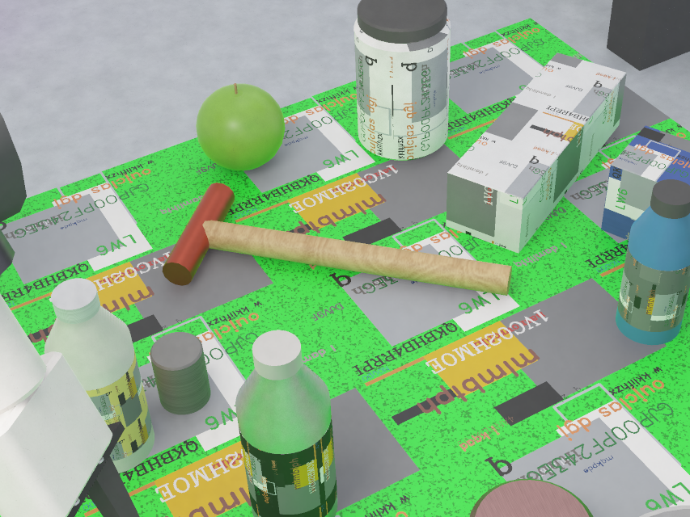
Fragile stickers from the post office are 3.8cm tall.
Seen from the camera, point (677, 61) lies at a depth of 261cm.
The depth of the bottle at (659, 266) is 85.6cm.
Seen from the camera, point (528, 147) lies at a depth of 100.7cm.
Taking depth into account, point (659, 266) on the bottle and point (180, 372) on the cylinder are 36.4cm apart.
